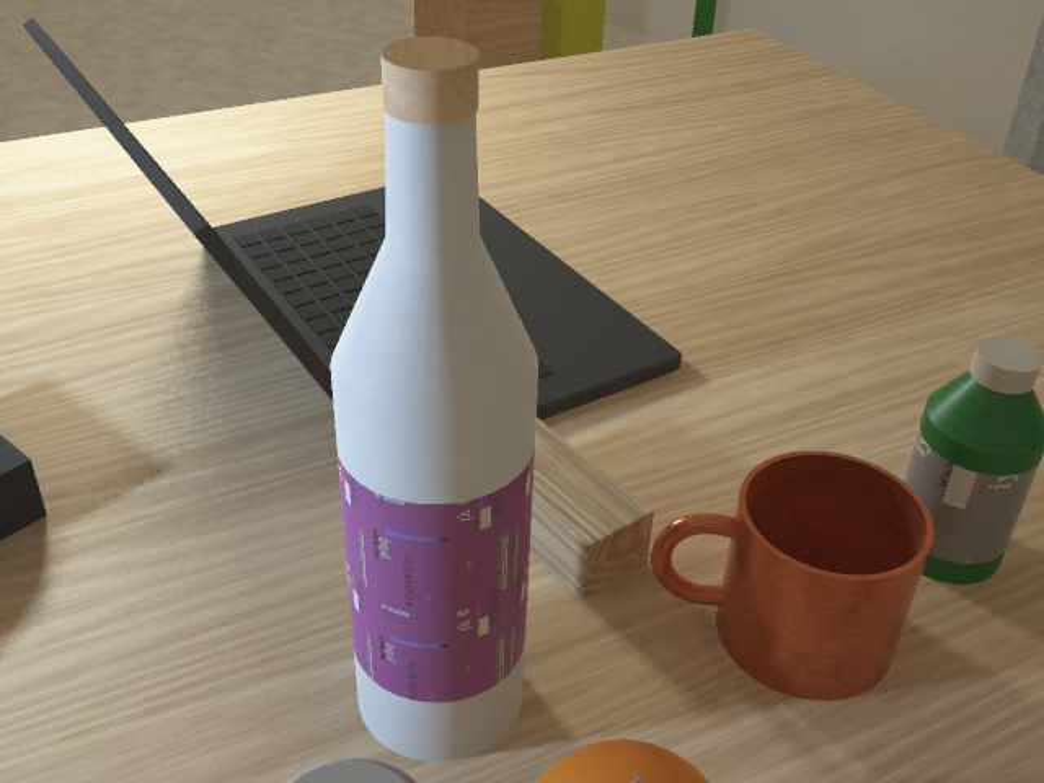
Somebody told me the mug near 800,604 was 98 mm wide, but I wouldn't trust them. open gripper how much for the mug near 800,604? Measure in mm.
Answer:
about 115 mm
